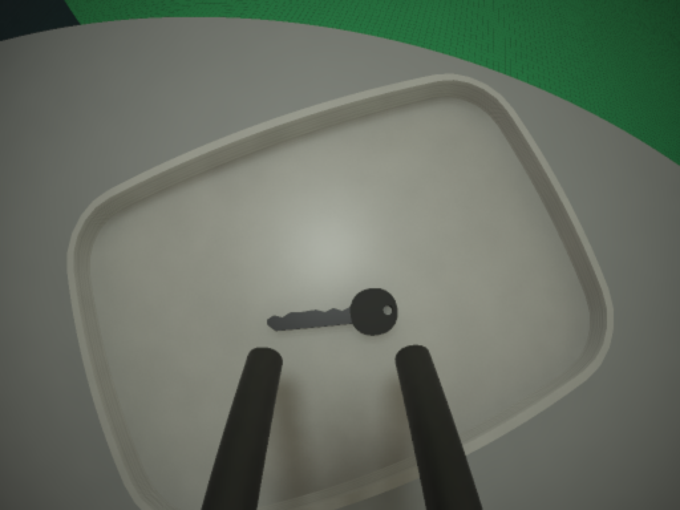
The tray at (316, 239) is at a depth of 15 cm.
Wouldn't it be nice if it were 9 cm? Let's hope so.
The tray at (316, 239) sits 15 cm from the camera.
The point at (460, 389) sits 13 cm from the camera.
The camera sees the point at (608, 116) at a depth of 115 cm.
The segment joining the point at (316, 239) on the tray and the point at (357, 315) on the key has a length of 4 cm.
